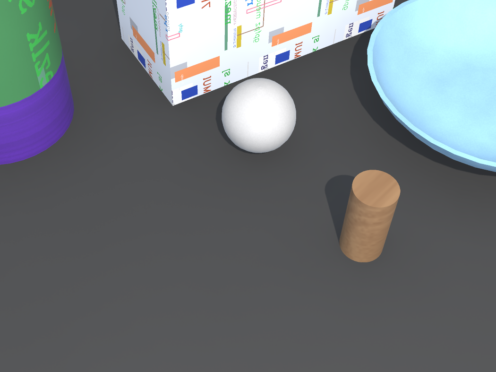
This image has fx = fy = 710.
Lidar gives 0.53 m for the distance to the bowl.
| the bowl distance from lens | 0.53 m. |
